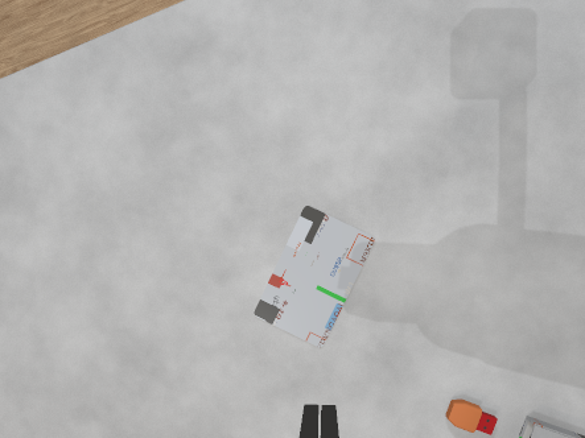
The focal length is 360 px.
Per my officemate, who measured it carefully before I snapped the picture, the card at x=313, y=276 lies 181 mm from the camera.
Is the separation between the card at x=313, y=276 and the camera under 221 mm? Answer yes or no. yes
